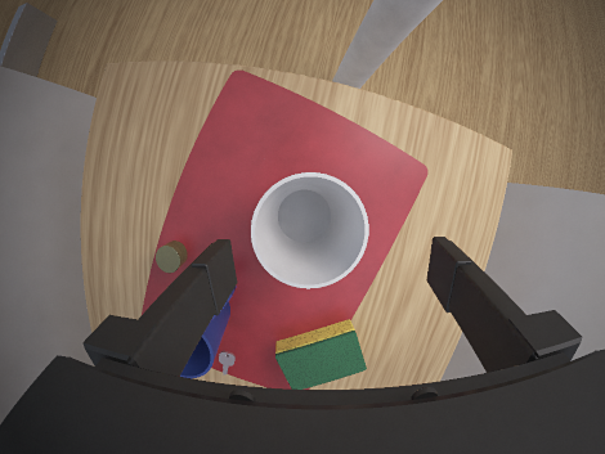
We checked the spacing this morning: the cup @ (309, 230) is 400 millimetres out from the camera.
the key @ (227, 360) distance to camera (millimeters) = 435
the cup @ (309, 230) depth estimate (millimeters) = 400
